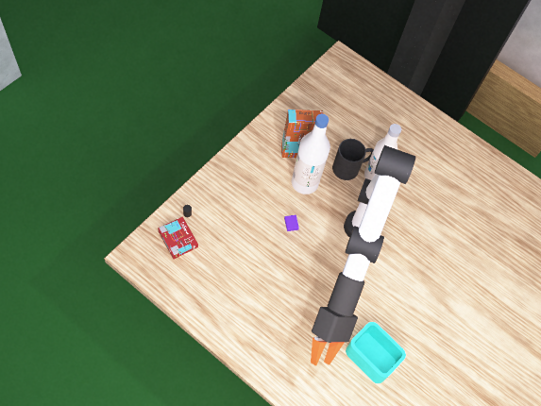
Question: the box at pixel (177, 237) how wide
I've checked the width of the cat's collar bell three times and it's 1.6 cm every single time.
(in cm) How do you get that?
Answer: Distance ≈ 166.2 cm
Opposite edges: (165, 243), (190, 231)
Size in pixels = √((190 − 165)² + (243 − 231)²) = 28 px
Focal length ≈ 670 px
Actual size = distance × size in pixels / focal length = 166.2 × 28 / 670 = 6.9 cm
